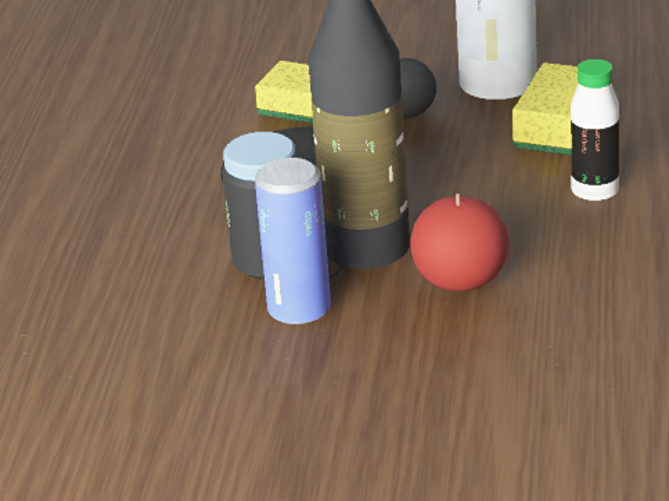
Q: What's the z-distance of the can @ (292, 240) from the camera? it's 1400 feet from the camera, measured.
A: That 1400 feet doesn't fit this picture. I'd estimate 5.7 feet.
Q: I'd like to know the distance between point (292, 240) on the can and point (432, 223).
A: Around 0.4 feet, point to point.
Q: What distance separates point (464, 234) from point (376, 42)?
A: Looks like 0.6 feet.
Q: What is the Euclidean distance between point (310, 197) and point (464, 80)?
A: They're about 1.4 feet apart.
